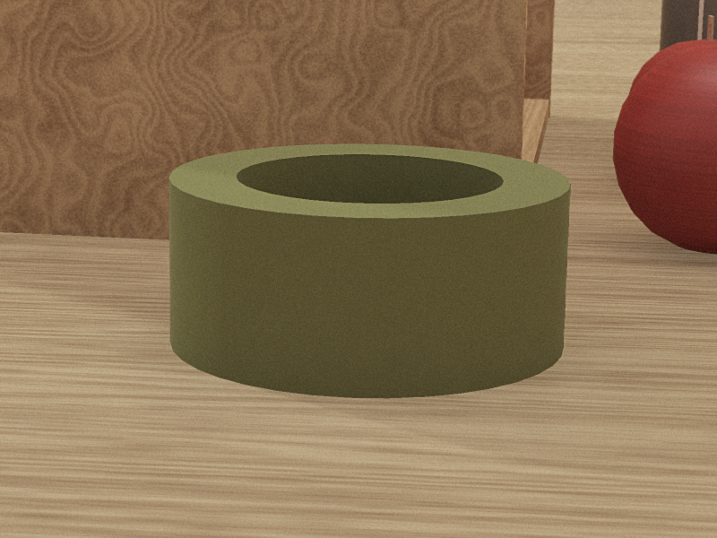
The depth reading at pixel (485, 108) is 642 mm.
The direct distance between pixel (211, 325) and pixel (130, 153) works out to 175 mm.
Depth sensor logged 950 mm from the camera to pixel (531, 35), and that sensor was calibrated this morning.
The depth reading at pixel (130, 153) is 658 mm.
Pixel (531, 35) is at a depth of 950 mm.
